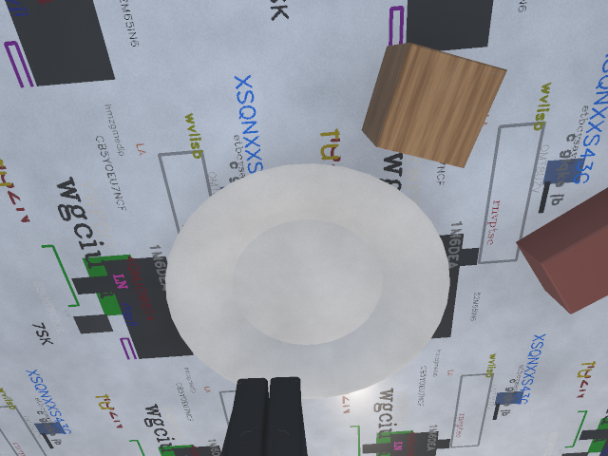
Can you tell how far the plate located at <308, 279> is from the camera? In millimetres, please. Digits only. 216
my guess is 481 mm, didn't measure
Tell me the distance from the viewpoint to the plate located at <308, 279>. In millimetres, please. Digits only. 216
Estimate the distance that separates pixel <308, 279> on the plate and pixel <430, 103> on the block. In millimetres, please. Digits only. 121
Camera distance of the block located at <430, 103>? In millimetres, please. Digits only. 139
